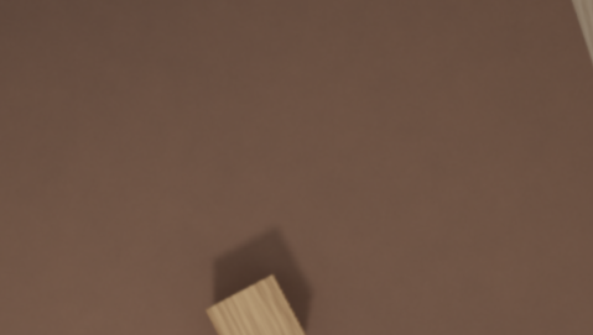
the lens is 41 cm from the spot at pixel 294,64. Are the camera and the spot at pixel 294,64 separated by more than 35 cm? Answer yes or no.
yes
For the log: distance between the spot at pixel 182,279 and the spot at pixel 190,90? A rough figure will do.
13 cm
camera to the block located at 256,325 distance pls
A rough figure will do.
34 cm
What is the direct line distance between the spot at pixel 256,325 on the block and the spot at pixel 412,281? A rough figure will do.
11 cm
